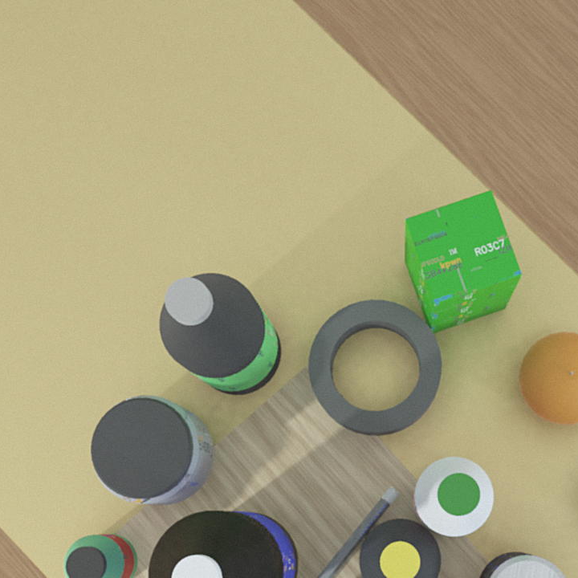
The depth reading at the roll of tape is 1.199 m.
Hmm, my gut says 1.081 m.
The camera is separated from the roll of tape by 1.199 m.
